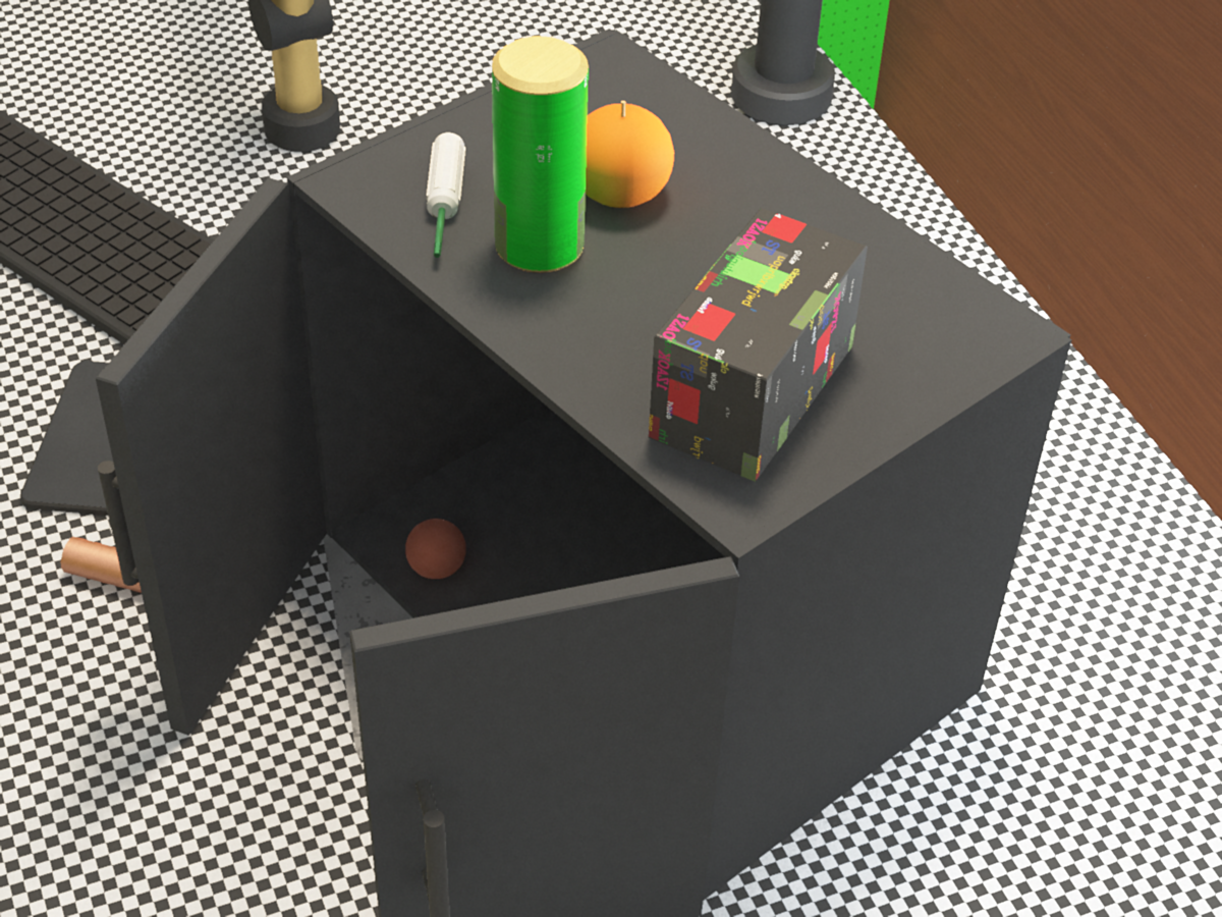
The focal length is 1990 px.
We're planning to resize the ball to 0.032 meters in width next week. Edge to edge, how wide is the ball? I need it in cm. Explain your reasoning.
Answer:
Distance ≈ 140.1 cm
Edges: (405, 548), (464, 548)
Apparent size = 464 - 405 = 59 px
Real size = distance * apparent size / focal length = 140.1 * 59 / 1990 = 4.2 cm
